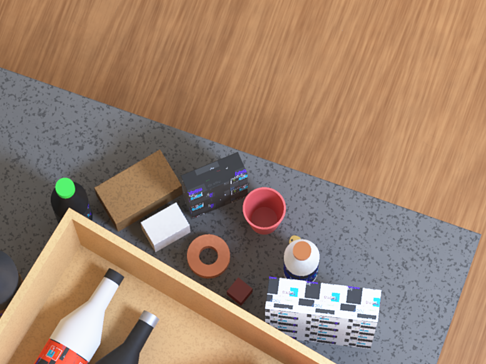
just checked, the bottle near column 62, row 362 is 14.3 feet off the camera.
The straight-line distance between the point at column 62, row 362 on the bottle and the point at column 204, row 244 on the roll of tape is 1 foot.
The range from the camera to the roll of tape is 14.6 feet.
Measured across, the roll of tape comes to 0.2 feet.
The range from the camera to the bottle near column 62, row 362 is 14.3 feet.
